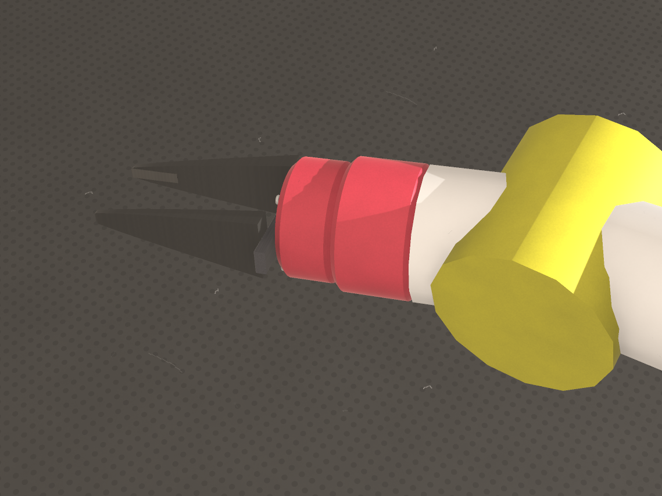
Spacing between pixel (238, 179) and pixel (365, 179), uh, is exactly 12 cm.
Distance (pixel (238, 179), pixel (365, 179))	12 cm
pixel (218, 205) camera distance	116.3 cm
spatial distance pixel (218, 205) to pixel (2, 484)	37.4 cm
